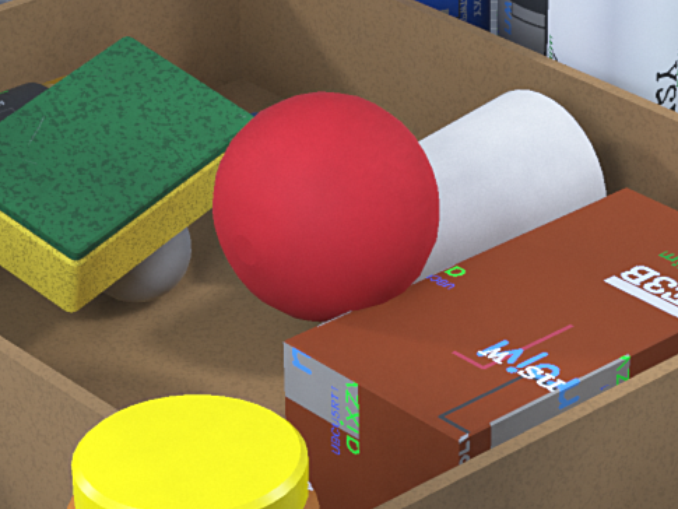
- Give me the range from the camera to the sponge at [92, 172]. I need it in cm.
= 106.6
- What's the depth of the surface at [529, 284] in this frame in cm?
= 100
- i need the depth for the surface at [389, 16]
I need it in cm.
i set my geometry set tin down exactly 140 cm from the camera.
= 121.1
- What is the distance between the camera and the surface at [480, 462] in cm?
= 88.5
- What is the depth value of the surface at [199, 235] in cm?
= 117.4
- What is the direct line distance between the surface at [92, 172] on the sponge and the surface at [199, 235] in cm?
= 11.5
